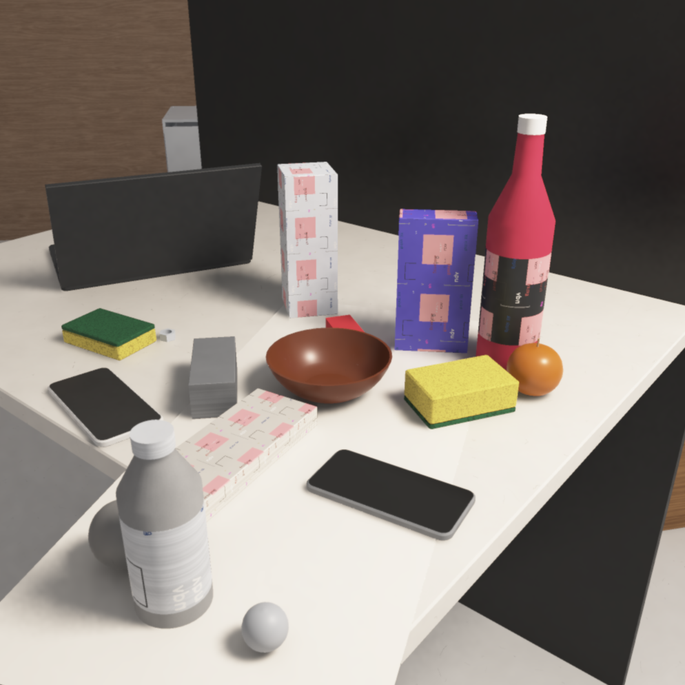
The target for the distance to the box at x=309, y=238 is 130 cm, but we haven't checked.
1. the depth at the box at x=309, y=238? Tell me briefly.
Maybe 101 cm.
